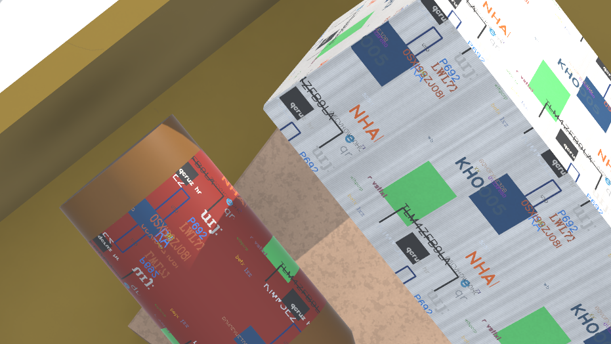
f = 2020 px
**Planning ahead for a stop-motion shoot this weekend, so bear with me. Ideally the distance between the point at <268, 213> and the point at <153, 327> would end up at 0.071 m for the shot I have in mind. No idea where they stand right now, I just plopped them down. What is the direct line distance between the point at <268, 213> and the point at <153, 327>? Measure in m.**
0.057

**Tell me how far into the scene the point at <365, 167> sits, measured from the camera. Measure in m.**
0.611

